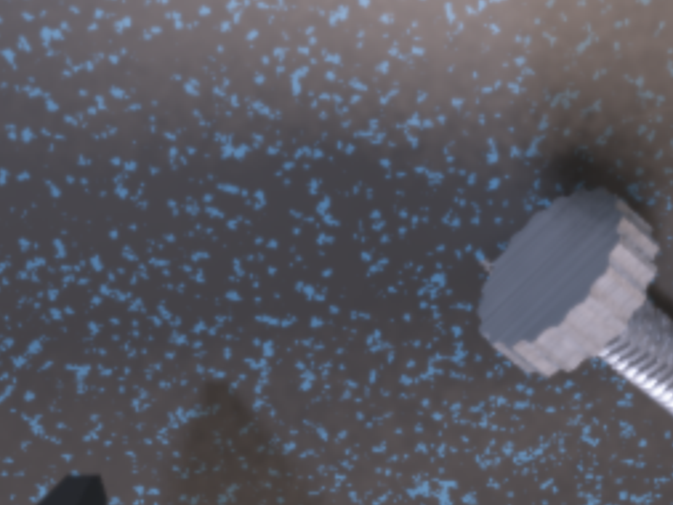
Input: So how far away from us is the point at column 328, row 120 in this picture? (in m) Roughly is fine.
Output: 0.13
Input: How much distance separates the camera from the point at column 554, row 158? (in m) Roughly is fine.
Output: 0.14
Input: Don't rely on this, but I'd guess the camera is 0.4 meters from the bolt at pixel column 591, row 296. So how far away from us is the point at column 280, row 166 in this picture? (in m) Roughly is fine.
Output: 0.14
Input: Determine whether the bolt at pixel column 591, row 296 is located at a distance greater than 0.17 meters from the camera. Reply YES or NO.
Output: NO
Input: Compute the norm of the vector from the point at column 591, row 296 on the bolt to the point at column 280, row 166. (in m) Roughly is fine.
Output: 0.04
